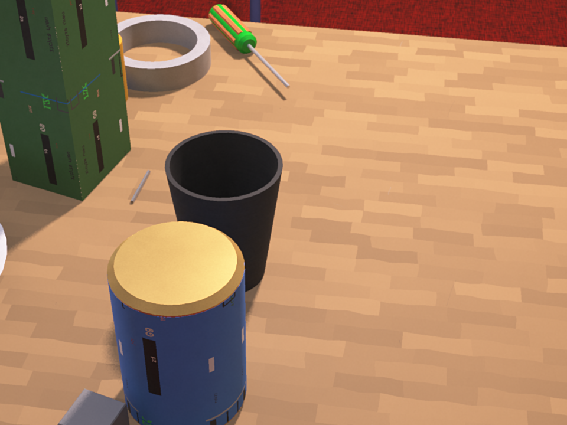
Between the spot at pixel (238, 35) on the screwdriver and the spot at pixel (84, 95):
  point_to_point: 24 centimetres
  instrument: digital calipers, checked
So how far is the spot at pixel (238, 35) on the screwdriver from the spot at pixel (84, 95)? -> 24 centimetres
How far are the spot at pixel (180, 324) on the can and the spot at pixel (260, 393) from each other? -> 11.4 centimetres
